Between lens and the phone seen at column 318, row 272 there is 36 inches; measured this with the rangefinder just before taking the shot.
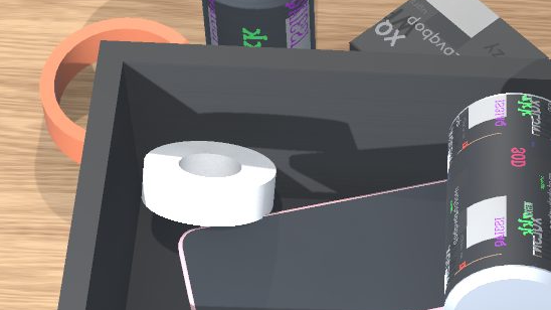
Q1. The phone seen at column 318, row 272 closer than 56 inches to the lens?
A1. yes

